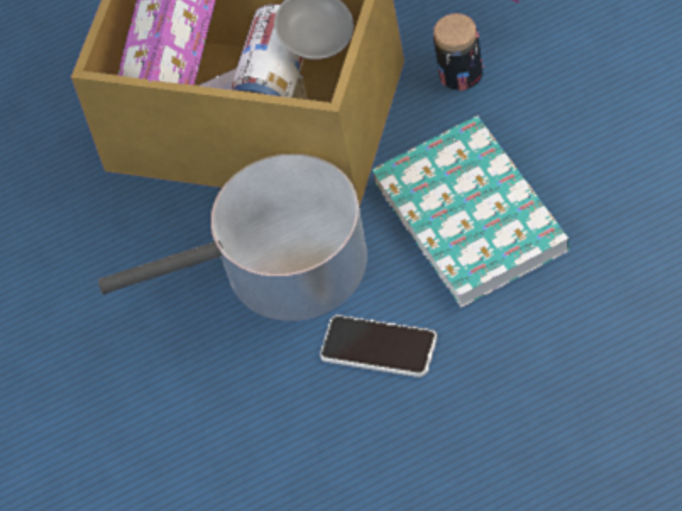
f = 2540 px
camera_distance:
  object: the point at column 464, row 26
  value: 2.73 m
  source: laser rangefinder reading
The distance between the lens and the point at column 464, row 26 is 2.73 m.
